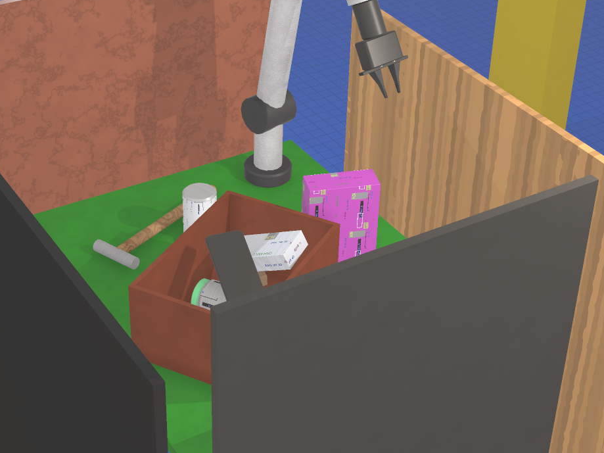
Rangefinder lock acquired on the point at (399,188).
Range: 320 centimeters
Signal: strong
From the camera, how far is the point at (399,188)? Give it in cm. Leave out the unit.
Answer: 320
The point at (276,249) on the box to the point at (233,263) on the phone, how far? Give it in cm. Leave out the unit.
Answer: 9
